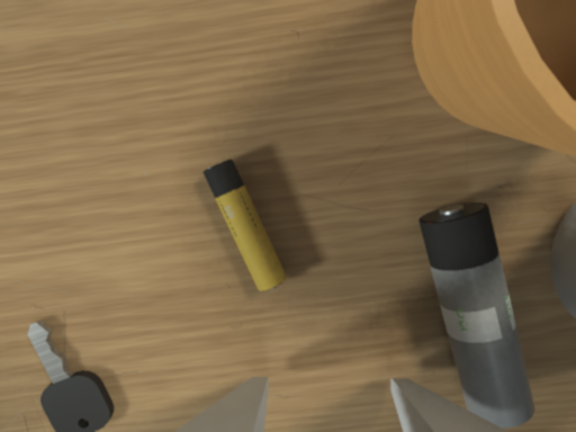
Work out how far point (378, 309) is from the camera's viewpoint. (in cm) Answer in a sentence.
The distance from the camera to point (378, 309) is 15 centimeters.
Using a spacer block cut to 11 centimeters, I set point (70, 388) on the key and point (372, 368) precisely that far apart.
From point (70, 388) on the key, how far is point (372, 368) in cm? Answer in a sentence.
The vector from point (70, 388) on the key to point (372, 368) has a length of 11 centimeters.
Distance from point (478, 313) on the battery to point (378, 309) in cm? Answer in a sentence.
The 3D distance between point (478, 313) on the battery and point (378, 309) comes to 3 centimeters.
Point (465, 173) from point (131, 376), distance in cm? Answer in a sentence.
Measured in 3D, the distance from point (465, 173) to point (131, 376) is 14 centimeters.
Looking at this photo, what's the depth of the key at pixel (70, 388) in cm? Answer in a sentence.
The camera is separated from the key at pixel (70, 388) by 15 centimeters.
